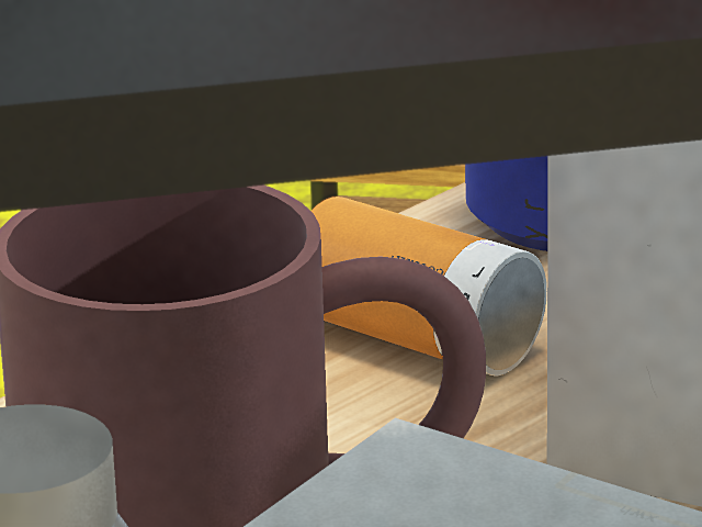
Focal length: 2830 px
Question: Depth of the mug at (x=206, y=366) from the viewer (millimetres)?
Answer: The mug at (x=206, y=366) sits about 588 mm away.

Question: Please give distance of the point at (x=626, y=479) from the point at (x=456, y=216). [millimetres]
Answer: Looks like 164 mm.

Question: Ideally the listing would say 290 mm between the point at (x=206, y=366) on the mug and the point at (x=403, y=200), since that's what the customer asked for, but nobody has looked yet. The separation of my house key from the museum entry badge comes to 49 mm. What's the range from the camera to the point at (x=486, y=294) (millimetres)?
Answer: It's about 712 mm away.

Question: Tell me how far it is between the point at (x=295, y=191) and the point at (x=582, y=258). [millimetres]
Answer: Somewhere around 1849 mm.

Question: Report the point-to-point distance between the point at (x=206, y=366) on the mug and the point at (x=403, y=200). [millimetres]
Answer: Straight line: 1478 mm.

